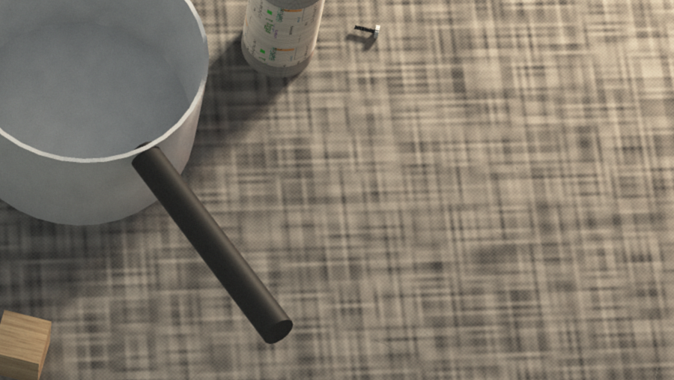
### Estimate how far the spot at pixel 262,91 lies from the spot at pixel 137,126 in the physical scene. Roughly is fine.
about 0.1m

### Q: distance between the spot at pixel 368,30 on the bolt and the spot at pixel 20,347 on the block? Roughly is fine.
about 0.4m

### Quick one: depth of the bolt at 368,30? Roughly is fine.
about 2.2m

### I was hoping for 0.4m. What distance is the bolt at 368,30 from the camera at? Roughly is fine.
about 2.2m

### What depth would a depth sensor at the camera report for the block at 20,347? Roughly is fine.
about 2.1m

